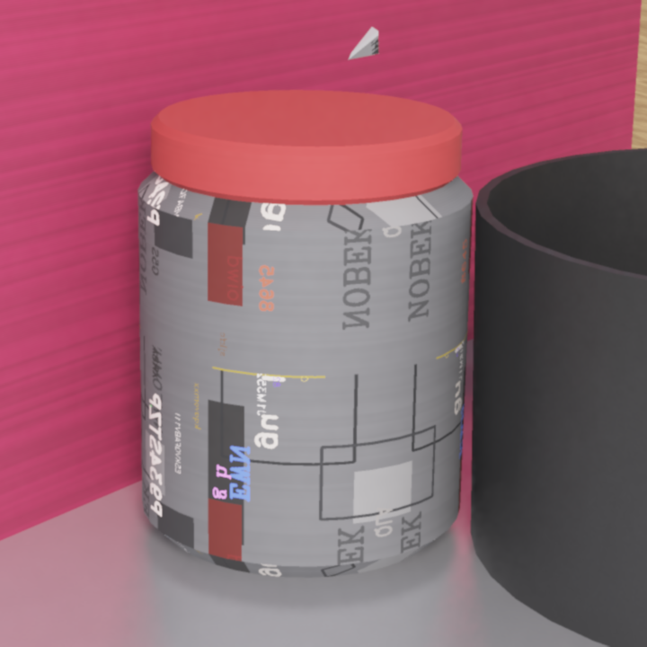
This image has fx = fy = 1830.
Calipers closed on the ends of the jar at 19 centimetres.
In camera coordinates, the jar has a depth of 63.9 centimetres.
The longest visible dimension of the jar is 19 centimetres.
